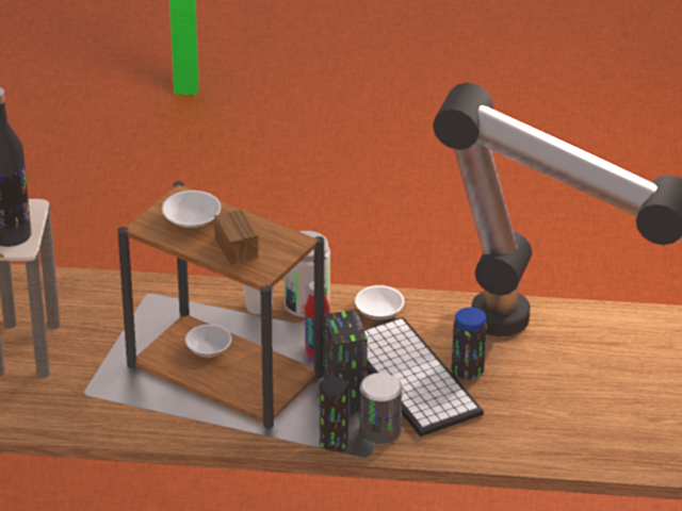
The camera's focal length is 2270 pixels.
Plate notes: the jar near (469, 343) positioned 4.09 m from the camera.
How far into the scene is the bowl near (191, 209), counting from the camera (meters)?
approximately 4.03 m

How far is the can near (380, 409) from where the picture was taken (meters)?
approximately 3.95 m

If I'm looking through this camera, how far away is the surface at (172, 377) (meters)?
approximately 4.13 m

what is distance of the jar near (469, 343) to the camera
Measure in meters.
4.09 m

